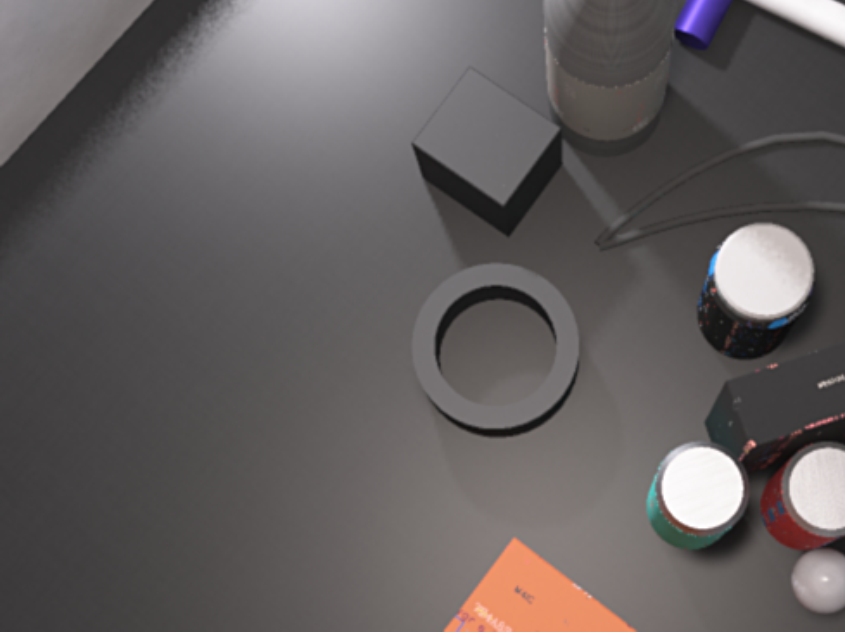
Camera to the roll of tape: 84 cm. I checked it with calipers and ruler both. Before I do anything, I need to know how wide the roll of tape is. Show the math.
Depth ≈ 84.0 cm (from the question)
Edges: (424, 386), (571, 313)
Size in the image = √((571 − 424)² + (386 − 313)²) = 164 px
Focal length ≈ 1840 px
Actual size = depth × size in the image / focal length = 84.0 × 164 / 1840 = 7.5 cm
